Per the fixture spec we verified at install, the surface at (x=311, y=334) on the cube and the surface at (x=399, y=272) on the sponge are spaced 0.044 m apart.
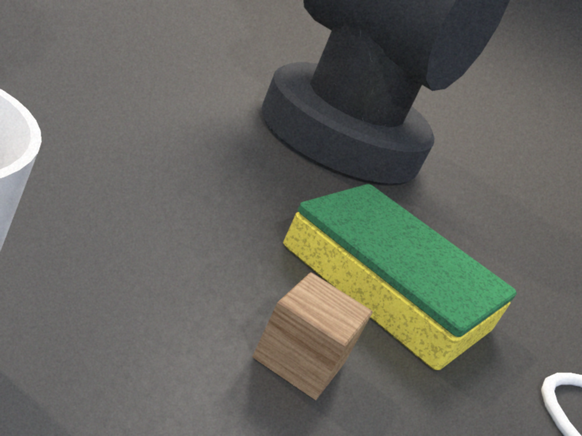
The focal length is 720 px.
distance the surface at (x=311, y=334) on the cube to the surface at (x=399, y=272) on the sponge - 0.044 m.
